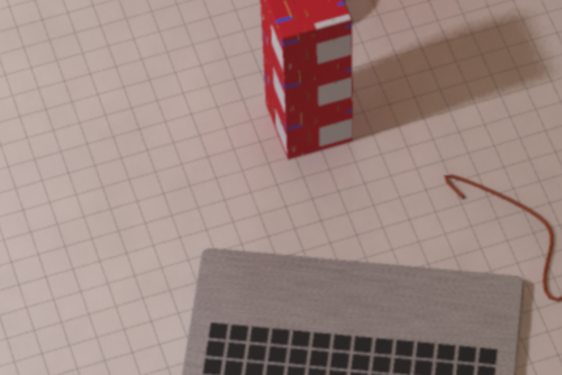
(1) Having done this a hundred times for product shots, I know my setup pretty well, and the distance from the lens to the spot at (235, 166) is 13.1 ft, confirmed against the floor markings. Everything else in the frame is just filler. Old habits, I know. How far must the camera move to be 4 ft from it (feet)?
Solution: 9.1 ft
